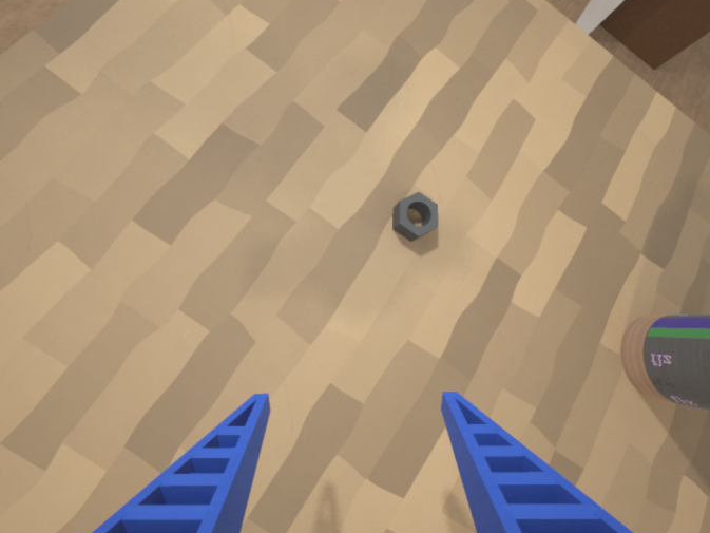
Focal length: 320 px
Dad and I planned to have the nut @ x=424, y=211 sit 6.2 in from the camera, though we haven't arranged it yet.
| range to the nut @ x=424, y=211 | 8.3 in |
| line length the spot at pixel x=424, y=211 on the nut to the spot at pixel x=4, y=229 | 9.3 in |
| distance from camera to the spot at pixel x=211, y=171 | 7.6 in |
